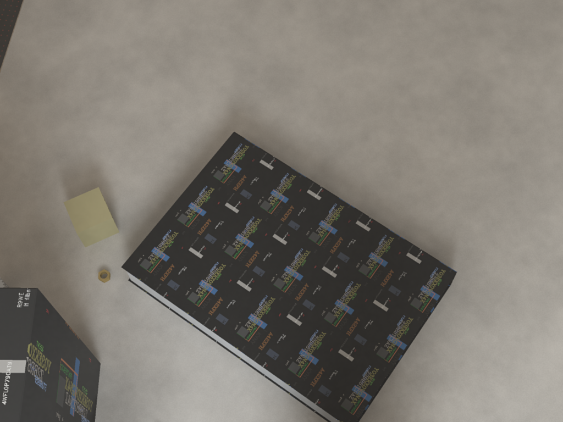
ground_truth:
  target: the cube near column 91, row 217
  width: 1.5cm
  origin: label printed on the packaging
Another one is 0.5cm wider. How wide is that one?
It works out to 2cm.
